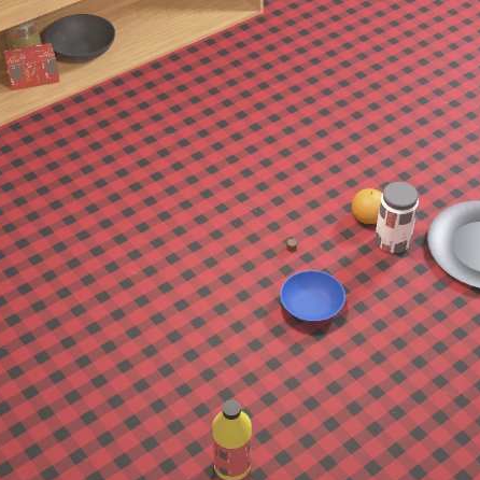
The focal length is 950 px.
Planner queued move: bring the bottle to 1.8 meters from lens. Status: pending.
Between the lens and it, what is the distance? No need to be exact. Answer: Relative to the camera, the bottle sits at a depth of 1.6 meters.
